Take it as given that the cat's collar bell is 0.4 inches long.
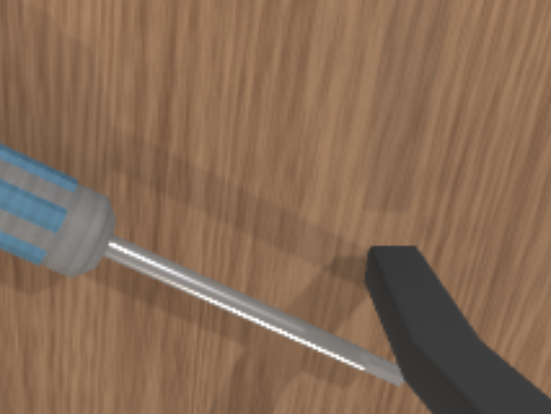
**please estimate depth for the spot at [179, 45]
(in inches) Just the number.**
4.7

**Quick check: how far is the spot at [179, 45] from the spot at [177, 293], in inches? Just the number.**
2.2

